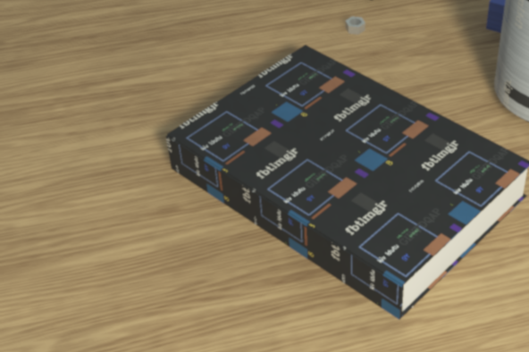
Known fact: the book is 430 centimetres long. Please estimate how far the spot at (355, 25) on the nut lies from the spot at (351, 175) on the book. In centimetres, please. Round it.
18 centimetres.

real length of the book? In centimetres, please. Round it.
About 18 centimetres, going by the photo. Is 430 centimetres a typo?

